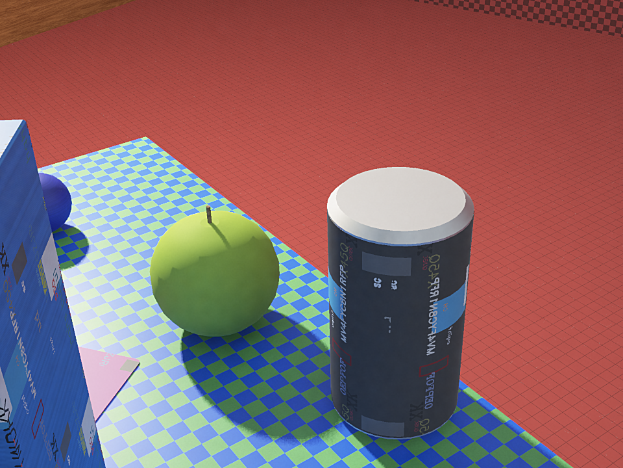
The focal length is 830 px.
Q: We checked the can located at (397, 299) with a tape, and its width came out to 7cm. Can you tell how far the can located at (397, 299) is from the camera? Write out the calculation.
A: Real size = 7.0 cm (your figure)
Endpoints: (329, 303), (465, 303)
Apparent size = 465 - 329 = 136 px
Depth = focal length × real size / apparent size = 830 × 7.0 / 136 = 42.7 cm
